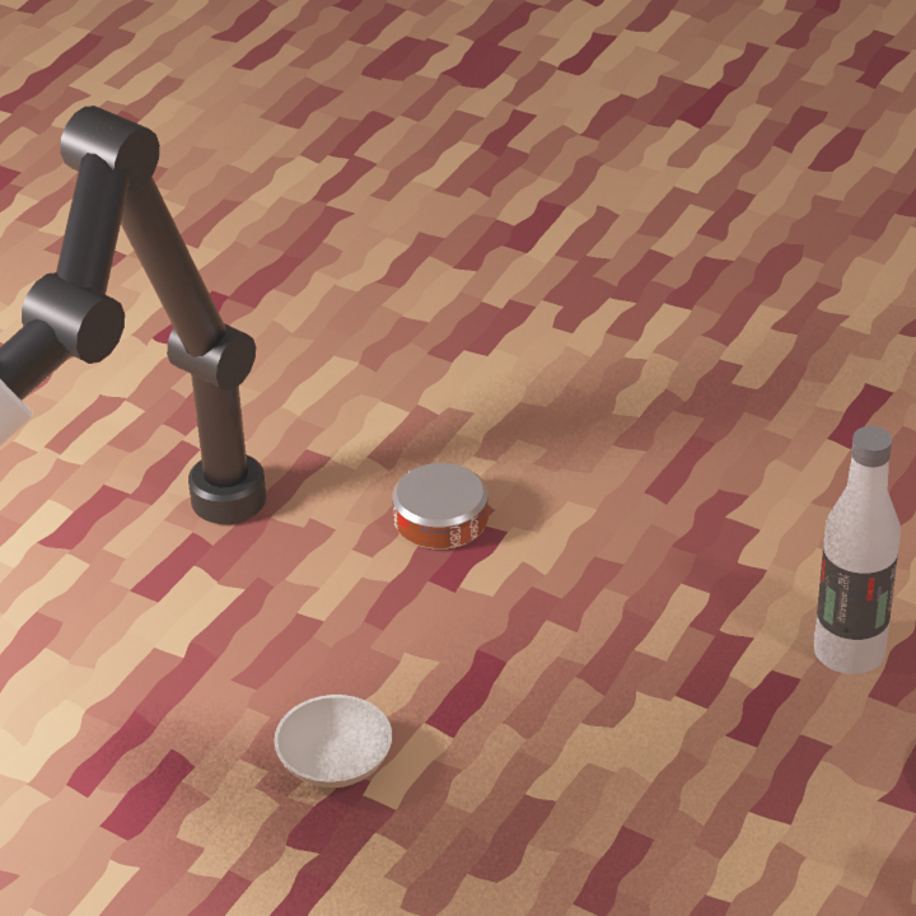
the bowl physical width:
0.09m
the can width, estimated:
0.08m
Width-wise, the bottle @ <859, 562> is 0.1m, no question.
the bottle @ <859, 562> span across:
0.1m
